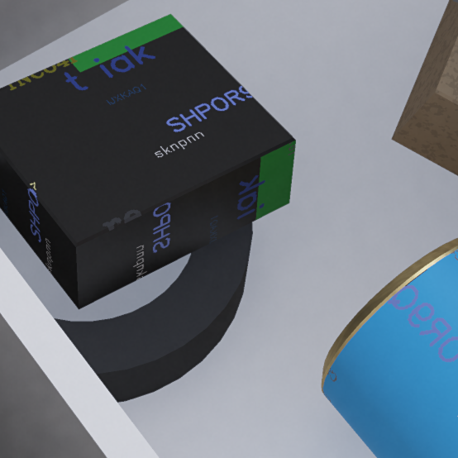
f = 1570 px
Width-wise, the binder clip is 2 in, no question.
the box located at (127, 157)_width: 3 in
